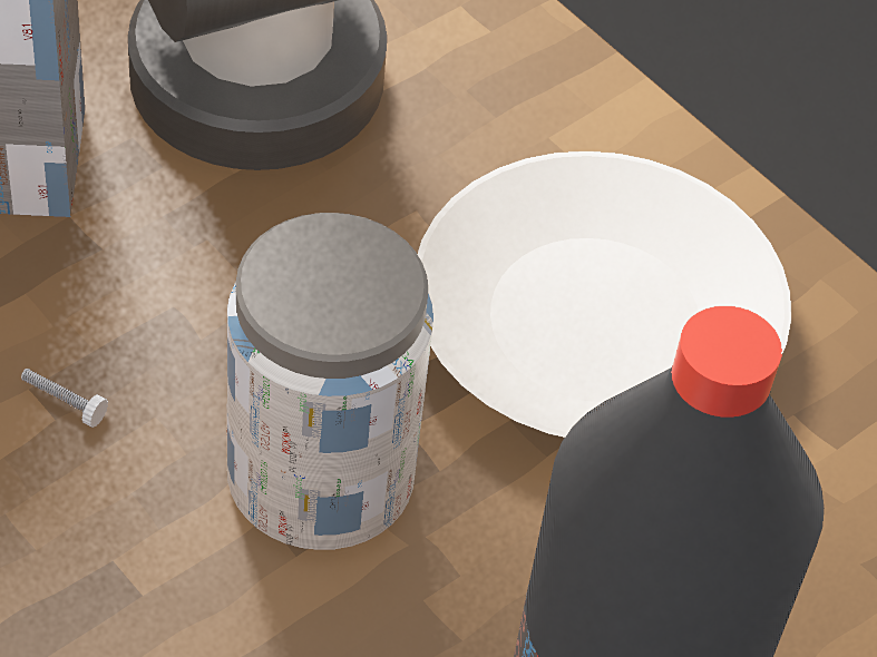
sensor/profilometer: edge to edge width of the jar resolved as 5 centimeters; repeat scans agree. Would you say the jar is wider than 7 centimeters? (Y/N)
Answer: N.
